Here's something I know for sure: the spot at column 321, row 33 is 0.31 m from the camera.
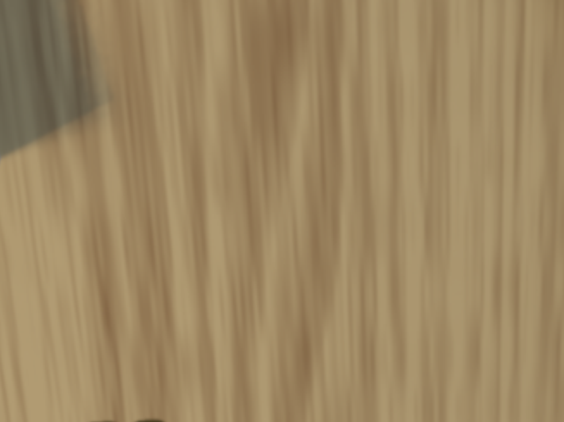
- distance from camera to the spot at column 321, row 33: 0.31 m
